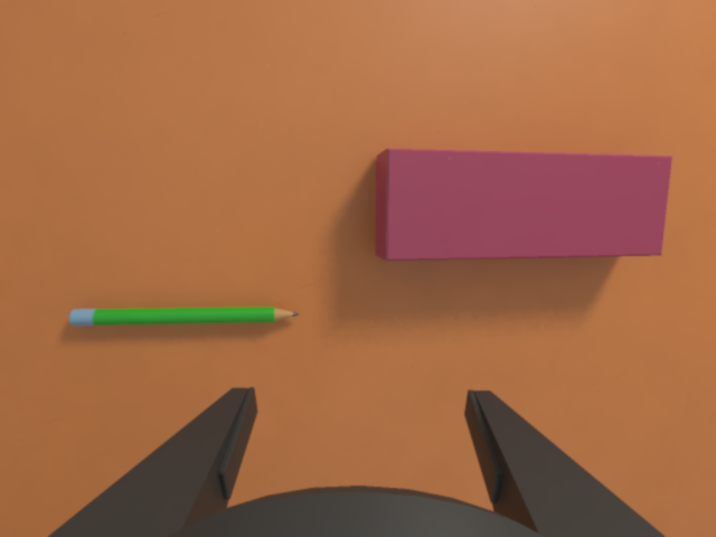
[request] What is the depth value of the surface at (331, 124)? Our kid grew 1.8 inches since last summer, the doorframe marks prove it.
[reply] 8.8 inches
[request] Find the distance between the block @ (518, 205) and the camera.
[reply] 8.6 inches
